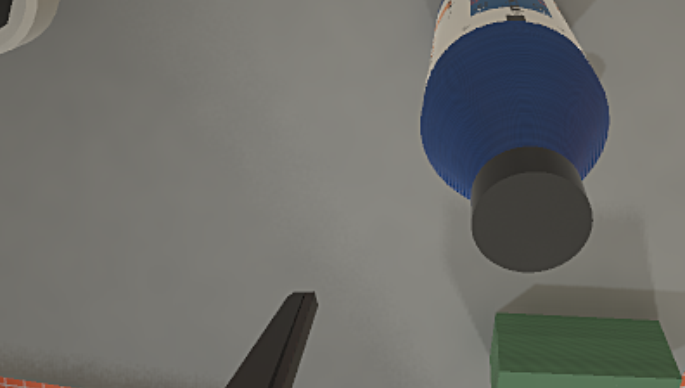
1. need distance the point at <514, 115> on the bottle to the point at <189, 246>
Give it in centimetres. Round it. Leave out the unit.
29
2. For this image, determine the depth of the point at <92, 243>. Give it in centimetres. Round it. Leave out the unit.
41
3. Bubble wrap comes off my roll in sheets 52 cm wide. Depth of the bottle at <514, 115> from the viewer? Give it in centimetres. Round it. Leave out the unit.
15
